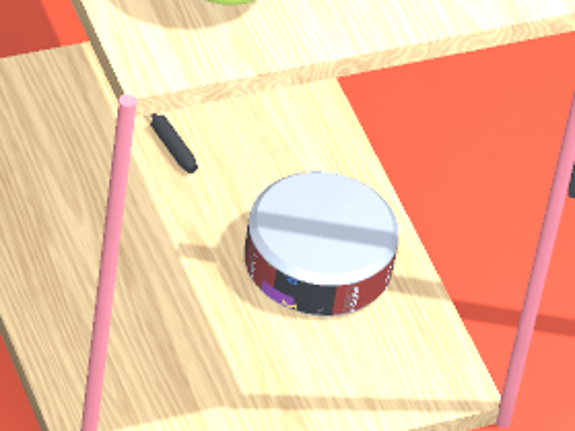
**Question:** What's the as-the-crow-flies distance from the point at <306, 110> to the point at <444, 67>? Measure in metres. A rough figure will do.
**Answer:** 0.1

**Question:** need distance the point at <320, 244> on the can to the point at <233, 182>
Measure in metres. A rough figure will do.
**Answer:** 0.1

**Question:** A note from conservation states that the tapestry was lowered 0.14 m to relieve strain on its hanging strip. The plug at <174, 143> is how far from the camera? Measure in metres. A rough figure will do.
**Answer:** 2.2

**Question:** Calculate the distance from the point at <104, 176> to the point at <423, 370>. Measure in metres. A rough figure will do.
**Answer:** 0.2

